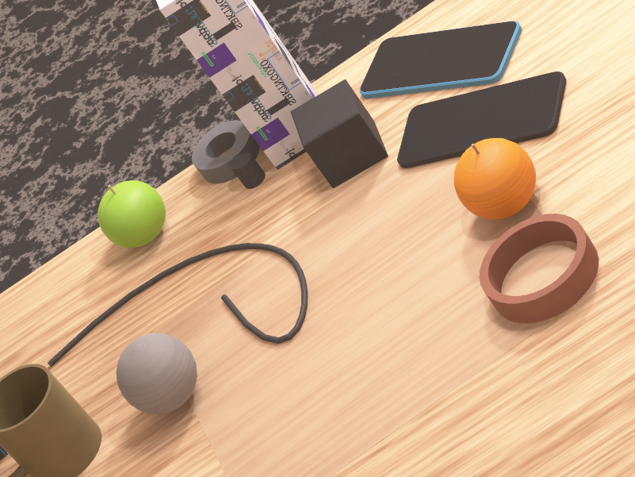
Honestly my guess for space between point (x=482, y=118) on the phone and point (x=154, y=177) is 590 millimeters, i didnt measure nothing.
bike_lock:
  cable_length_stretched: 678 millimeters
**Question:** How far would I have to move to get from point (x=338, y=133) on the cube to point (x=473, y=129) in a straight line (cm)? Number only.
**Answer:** 12

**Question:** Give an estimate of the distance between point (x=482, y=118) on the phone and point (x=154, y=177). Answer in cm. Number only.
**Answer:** 177

